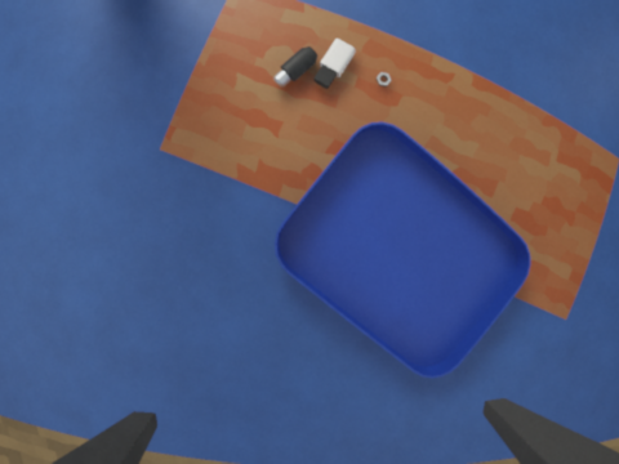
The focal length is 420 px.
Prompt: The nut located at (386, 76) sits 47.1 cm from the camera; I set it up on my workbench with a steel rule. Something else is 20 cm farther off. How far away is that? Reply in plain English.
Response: That comes to 67.1 cm.

